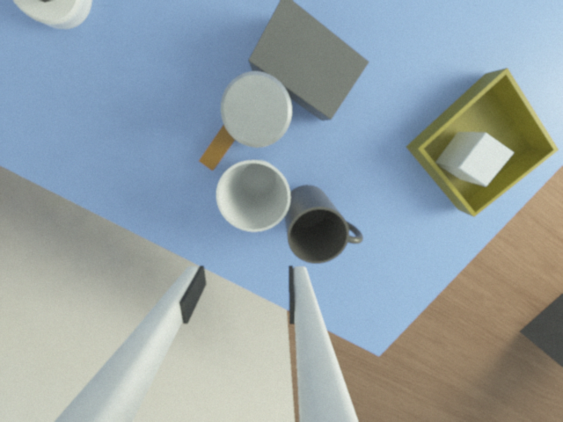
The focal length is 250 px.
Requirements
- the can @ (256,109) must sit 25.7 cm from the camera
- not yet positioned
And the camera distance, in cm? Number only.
25.9
